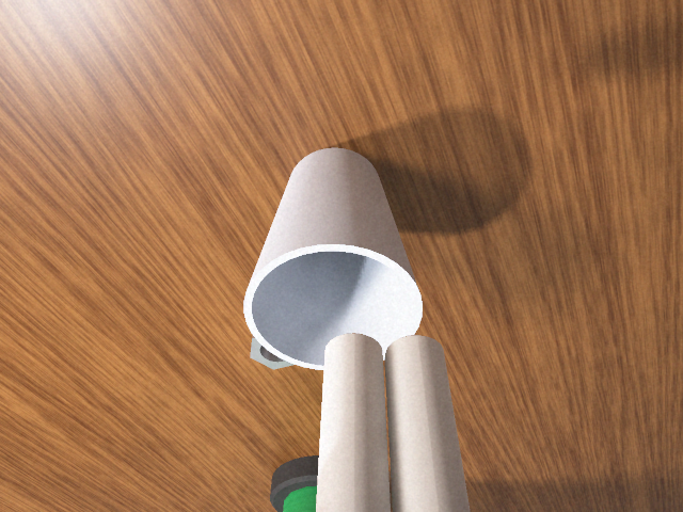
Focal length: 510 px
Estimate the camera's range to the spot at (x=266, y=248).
197 mm
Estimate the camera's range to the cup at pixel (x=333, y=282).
248 mm
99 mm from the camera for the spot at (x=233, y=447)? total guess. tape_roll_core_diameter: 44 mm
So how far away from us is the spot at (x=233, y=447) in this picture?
423 mm
